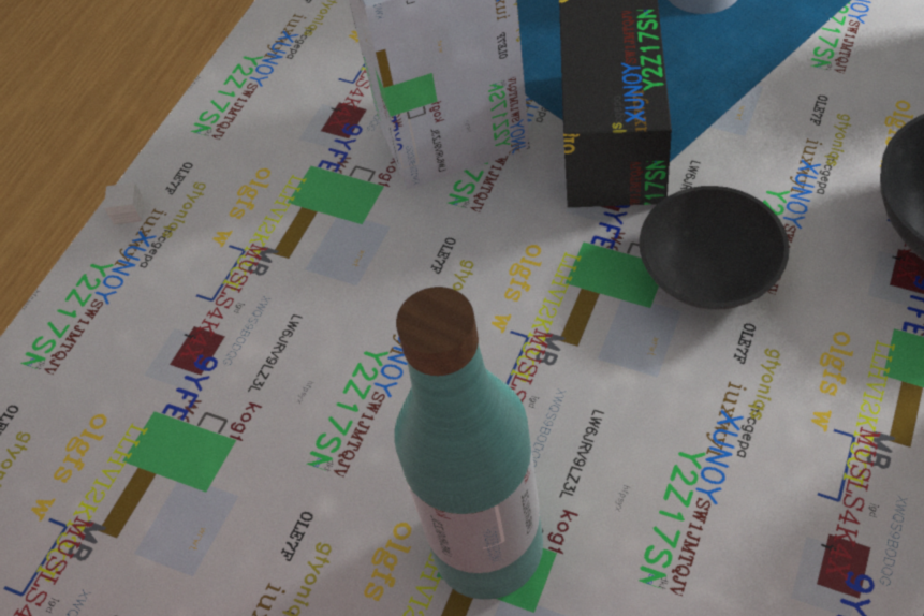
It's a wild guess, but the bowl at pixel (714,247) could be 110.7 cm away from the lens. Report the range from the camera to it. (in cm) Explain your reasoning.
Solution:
Real span ~ 8.6 cm
Opposite edges: (666, 198), (762, 295)
Span in pixels = sqrt((762 - 666)**2 + (295 - 198)**2) = 136 px
Focal length ~ 1140 px
Depth = focal length * real span / span in pixels = 1140 * 8.6 / 136 = 72.1 cm
